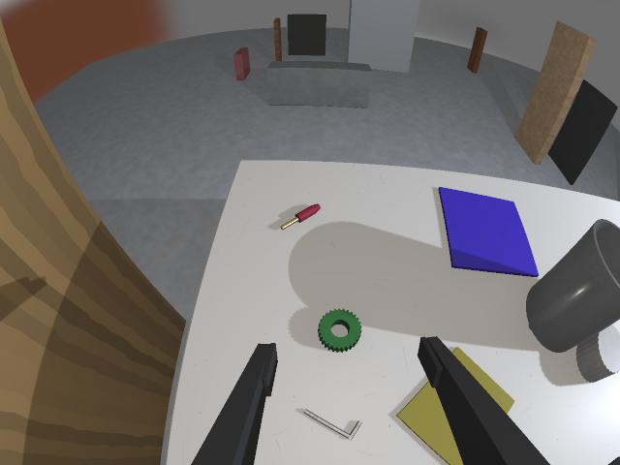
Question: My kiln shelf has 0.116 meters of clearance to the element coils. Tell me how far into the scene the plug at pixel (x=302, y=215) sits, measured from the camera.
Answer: 0.25 meters

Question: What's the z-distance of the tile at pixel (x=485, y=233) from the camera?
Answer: 0.242 meters

